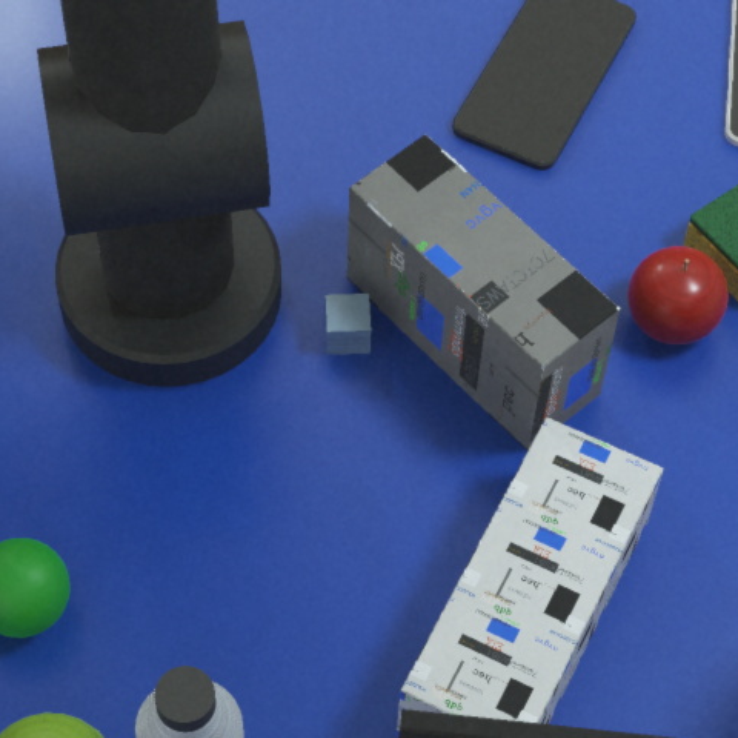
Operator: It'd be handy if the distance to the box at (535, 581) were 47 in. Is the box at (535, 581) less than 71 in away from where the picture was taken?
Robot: yes
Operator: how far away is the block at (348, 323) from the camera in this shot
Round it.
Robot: Depth: 51 in.
